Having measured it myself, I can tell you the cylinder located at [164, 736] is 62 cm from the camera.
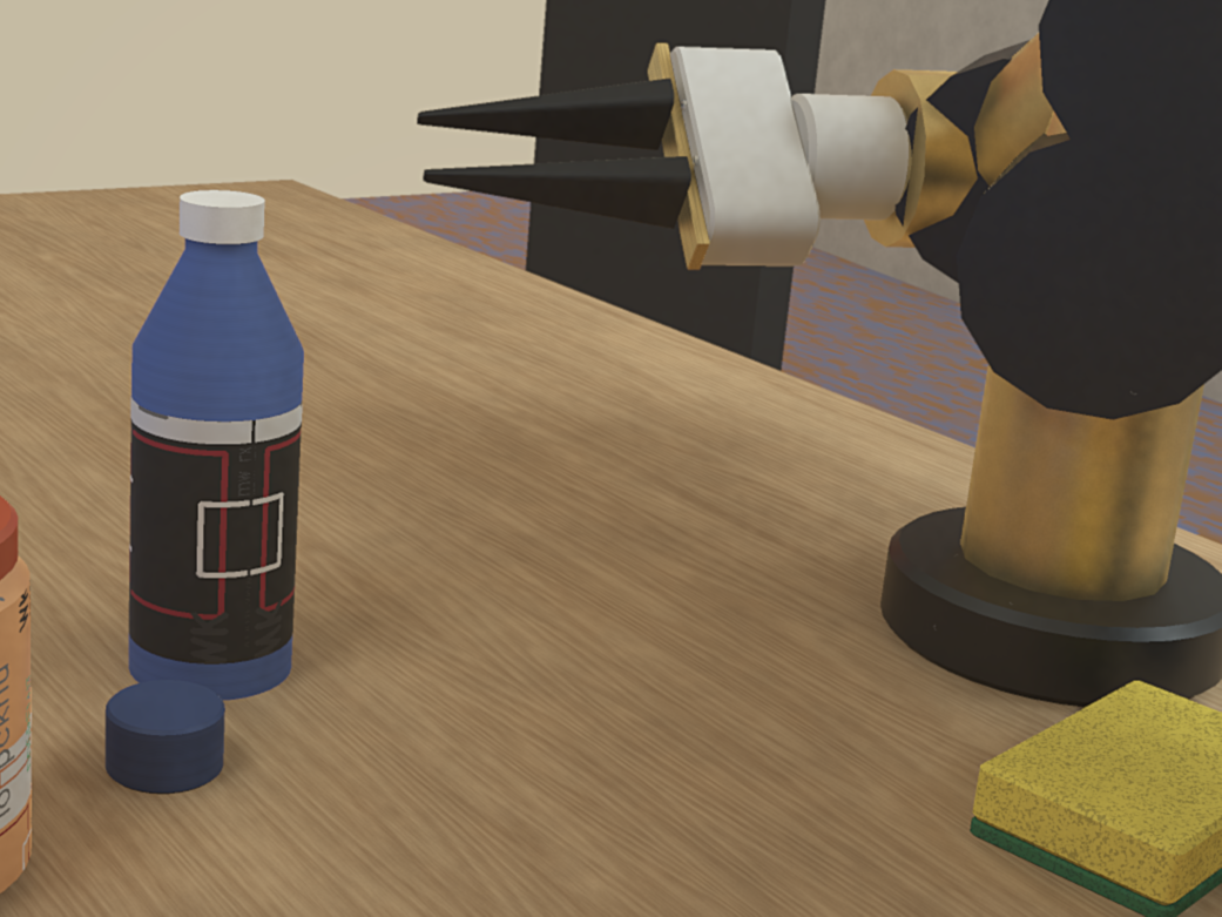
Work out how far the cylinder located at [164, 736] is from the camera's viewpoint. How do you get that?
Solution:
Depth: about 62.0 cm (given)
Answer: 62.0 cm
